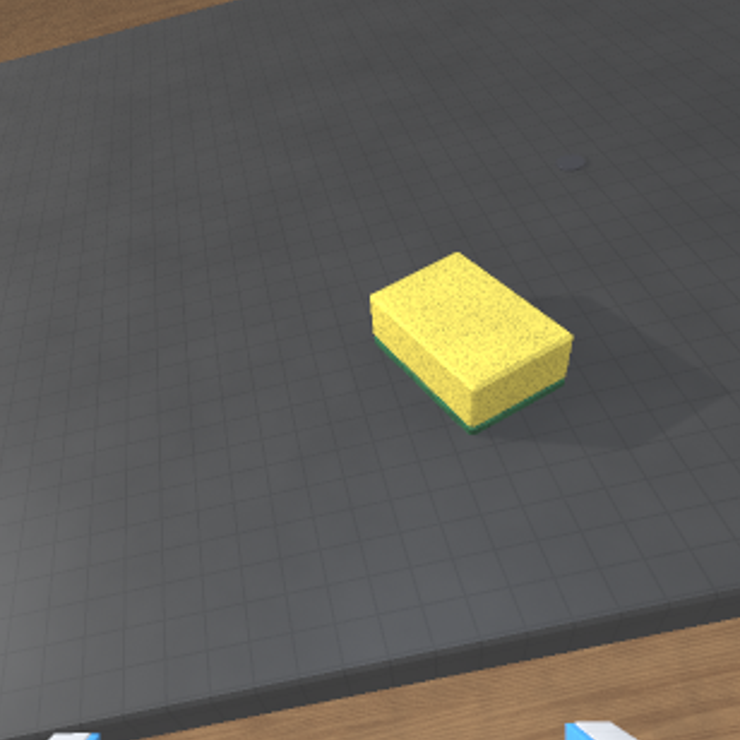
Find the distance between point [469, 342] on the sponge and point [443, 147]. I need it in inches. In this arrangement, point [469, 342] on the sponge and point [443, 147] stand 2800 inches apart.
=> It looks closer to 10 inches, so I'd double-check that 2800 inches.
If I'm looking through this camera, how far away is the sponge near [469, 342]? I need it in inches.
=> Roughly 14 inches.
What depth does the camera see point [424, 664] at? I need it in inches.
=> Roughly 11 inches.
